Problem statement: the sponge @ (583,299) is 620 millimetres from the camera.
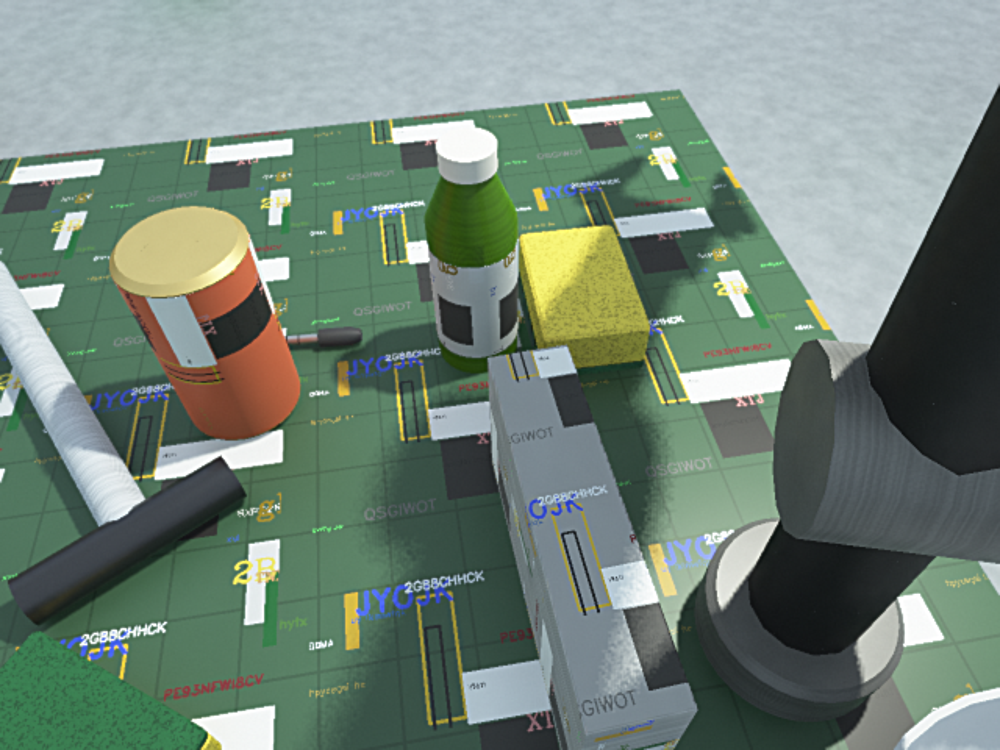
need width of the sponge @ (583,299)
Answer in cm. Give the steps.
Distance from the camera: about 62.0 cm (as stated)
Edge pixels: (527, 307), (638, 294)
Size in pixels = sqrt((638 - 527)^2 + (307 - 294)^2) = 112 px
Focal length: about 740 px
Actual size = distance from the camera * size in pixels / focal length = 62.0 * 112 / 740 = 9.4 cm
